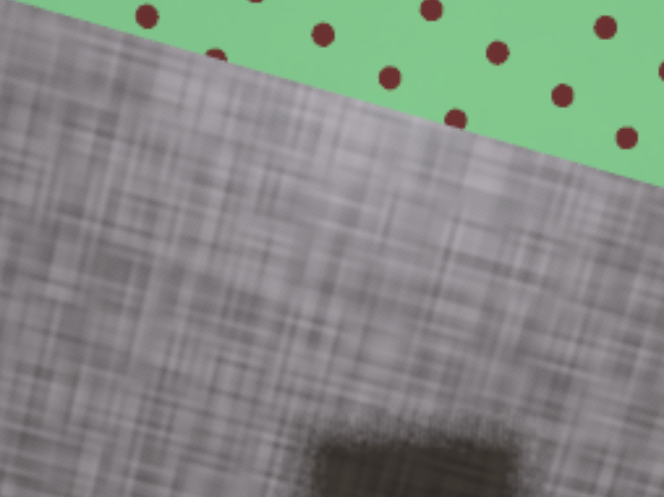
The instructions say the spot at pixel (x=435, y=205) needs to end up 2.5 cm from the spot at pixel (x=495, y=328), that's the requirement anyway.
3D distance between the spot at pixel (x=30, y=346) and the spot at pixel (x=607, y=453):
13.8 cm
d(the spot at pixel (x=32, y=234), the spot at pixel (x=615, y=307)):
13.6 cm
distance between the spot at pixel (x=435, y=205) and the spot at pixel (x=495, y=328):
3.2 cm
